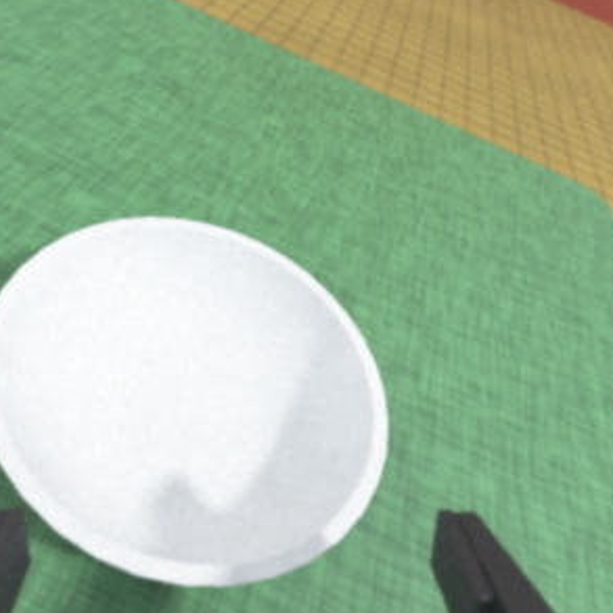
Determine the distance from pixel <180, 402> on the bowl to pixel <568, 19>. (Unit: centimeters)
60.7
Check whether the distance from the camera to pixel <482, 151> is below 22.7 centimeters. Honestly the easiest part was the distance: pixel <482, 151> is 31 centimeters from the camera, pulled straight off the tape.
no
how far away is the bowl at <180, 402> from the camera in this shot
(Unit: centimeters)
14.1
